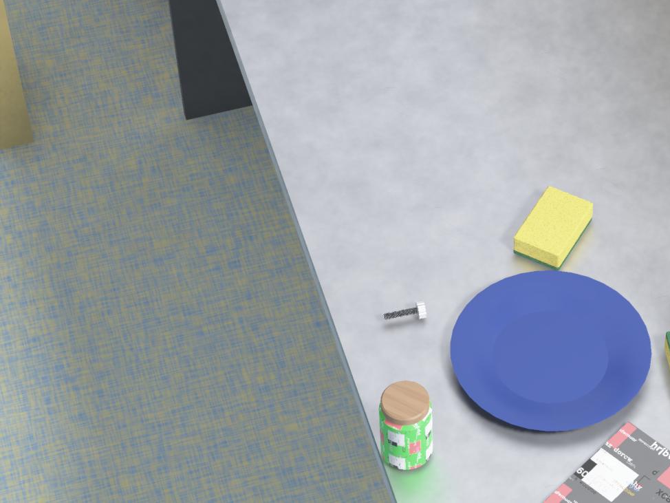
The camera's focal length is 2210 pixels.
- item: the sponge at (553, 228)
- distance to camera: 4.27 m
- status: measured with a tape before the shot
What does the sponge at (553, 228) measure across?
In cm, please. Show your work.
Depth = 427.0 cm (from the question)
Edge pixels: (530, 212), (576, 243)
Size in the image = sqrt((576 - 530)^2 + (243 - 212)^2) = 55 px
Real size = depth * size in the image / focal length = 427.0 * 55 / 2210 = 10.6 cm
